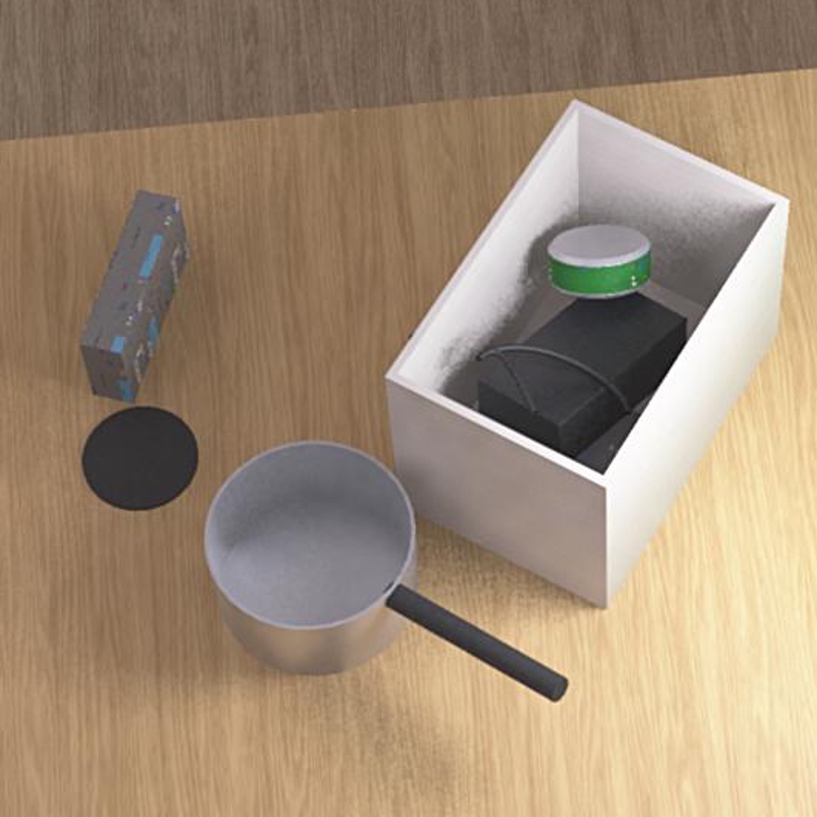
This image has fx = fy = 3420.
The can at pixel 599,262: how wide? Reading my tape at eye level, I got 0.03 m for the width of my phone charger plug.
0.08 m.
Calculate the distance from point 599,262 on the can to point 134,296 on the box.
0.4 m.
